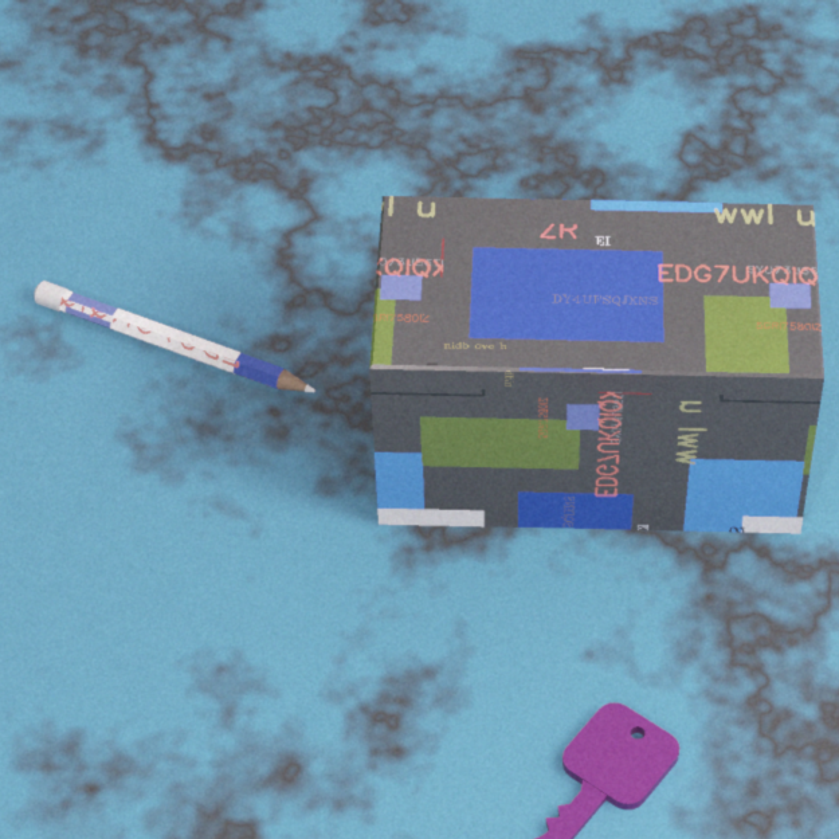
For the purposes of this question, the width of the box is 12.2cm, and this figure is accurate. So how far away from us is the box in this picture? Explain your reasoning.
Real size = 12.2 cm (your figure)
Edges: (371, 359), (823, 369)
Apparent size = √((823 - 371)² + (369 - 359)²) = 452 px
Focal length ≈ 2640 px
Depth = focal length · real size / apparent size = 2640 · 12.2 / 452 = 71.3 cm
